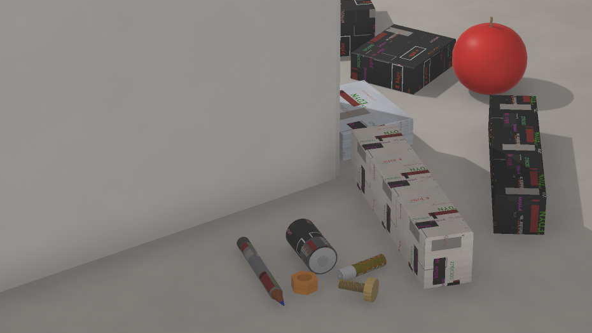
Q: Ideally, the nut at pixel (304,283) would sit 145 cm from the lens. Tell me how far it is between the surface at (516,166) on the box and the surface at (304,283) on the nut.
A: 24 cm
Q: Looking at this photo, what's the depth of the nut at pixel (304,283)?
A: 157 cm
